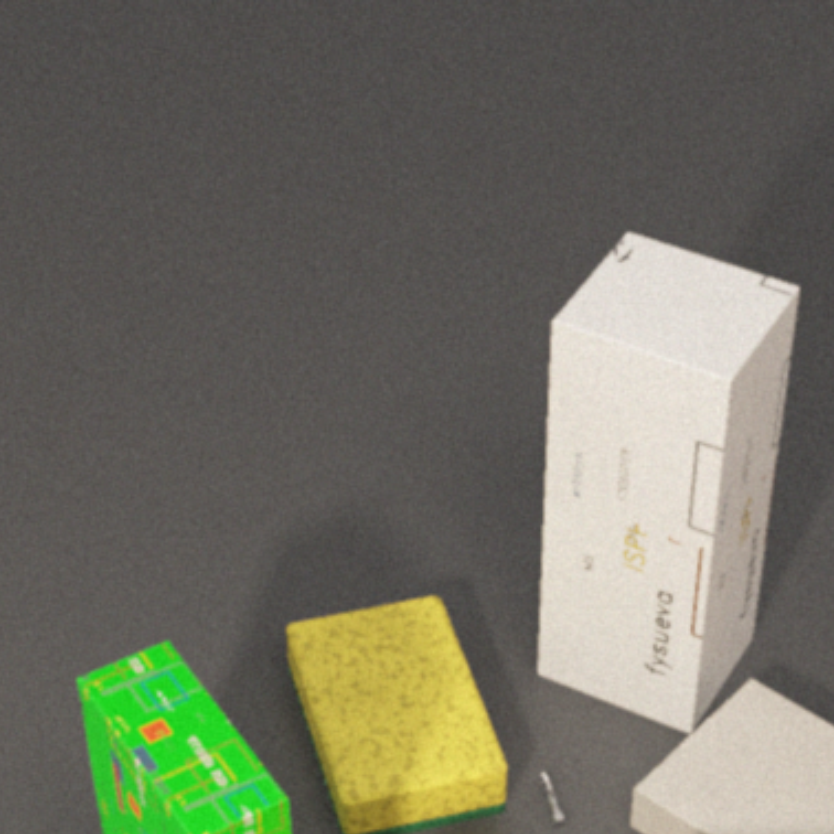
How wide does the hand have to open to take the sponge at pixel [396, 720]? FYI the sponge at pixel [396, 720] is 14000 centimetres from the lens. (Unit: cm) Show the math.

14000 centimetres can't be right, so I'll go by the picture.
Distance from the camera ≈ 101.4 cm
Opposite edges: (315, 744), (476, 692)
Size in pixels = √((476 − 315)² + (744 − 692)²) = 169 px
Focal length ≈ 2310 px
Physical size = distance from the camera × size in pixels ÷ focal length = 101.4 × 169 ÷ 2310 = 7.4 cm
